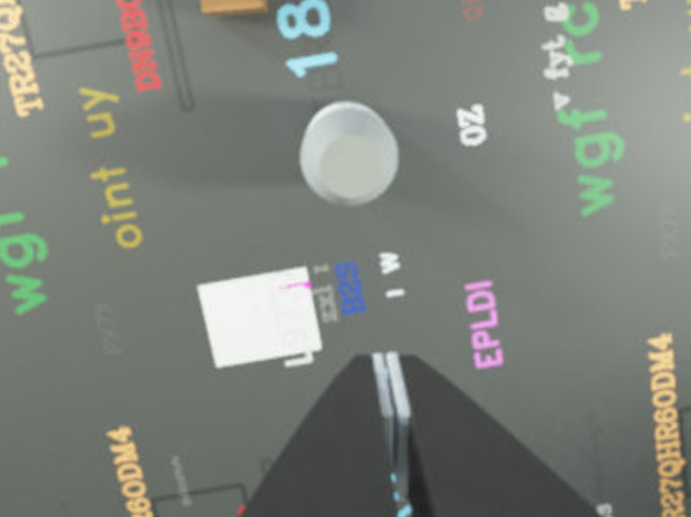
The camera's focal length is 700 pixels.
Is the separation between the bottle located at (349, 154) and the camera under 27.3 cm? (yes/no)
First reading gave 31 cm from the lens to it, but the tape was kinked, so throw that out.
no
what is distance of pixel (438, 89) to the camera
42.8 cm
